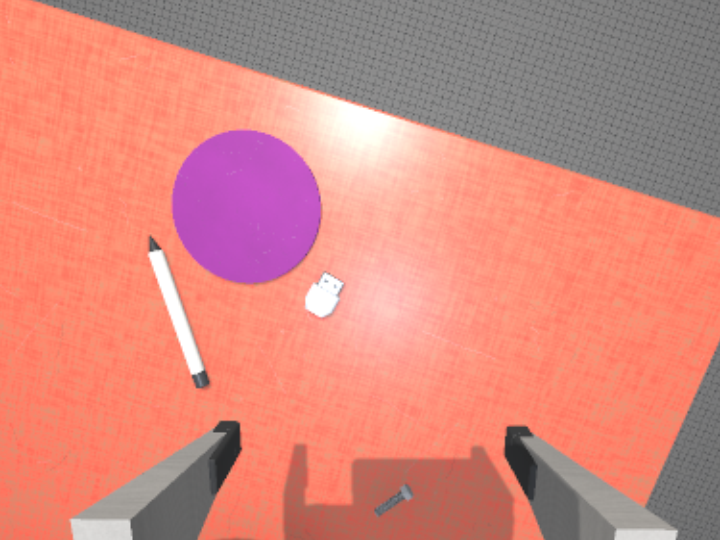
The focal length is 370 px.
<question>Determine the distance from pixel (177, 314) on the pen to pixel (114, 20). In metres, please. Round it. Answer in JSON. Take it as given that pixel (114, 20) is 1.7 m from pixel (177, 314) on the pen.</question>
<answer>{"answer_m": 1.7}</answer>
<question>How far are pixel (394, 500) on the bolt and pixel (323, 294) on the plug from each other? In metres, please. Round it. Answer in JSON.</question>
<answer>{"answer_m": 0.21}</answer>
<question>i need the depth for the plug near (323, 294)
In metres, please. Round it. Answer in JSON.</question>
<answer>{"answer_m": 0.33}</answer>
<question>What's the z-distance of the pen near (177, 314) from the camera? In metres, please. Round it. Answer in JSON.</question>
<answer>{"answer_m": 0.34}</answer>
